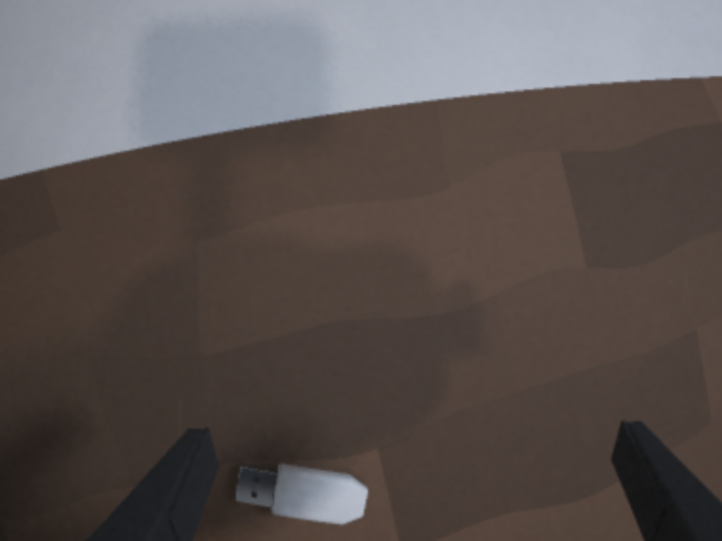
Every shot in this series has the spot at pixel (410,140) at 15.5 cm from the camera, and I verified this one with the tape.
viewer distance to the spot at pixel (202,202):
14.5 cm
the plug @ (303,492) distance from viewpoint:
13.8 cm
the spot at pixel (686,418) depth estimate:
16.5 cm
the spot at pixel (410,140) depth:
15.5 cm
